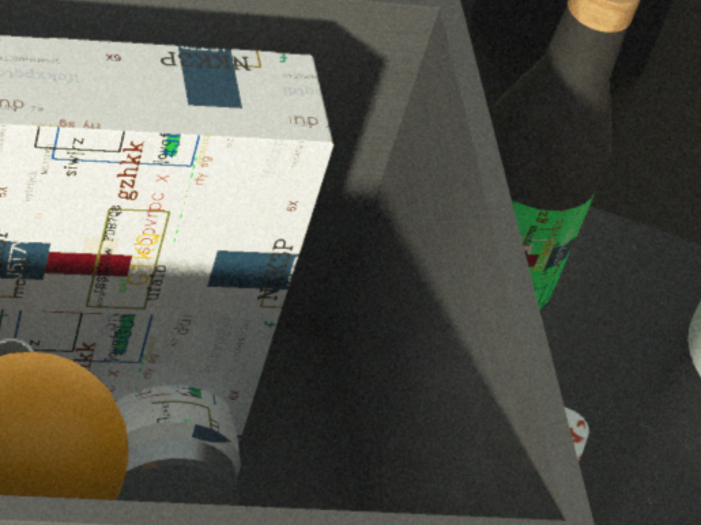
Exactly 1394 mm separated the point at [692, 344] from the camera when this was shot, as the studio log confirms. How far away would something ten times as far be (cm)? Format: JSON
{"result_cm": 1394}
